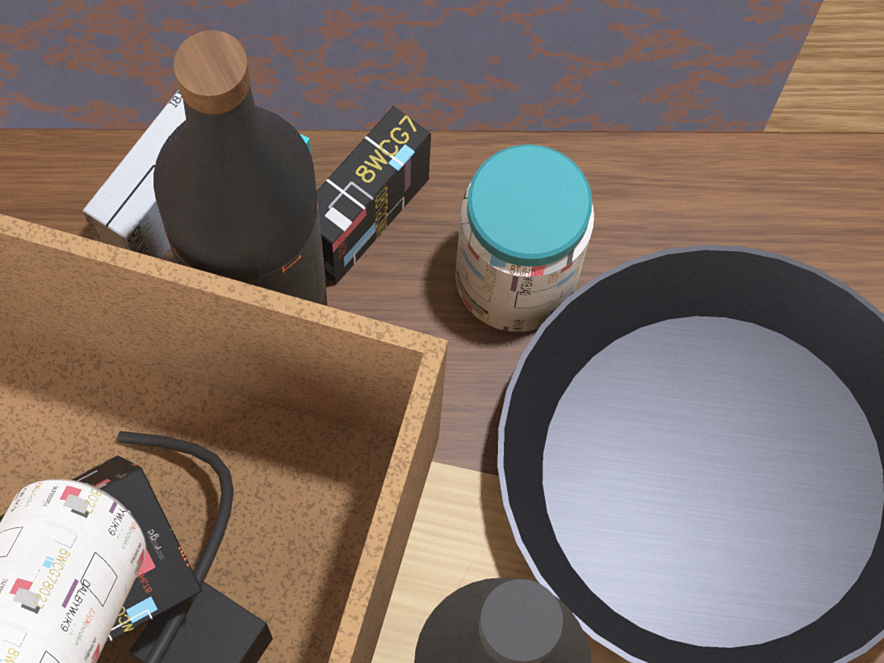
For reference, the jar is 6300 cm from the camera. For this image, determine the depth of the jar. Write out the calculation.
6300 cm can't be right, so I'll go by the picture.
Physical size ≈ 6.6 cm
Opposite edges: (460, 231), (587, 244)
Size in pixels = √((587 - 460)² + (244 - 231)²) = 128 px
Focal length ≈ 1770 px
Distance from the camera = focal length × physical size / size in pixels = 1770 × 6.6 / 128 = 91.3 cm
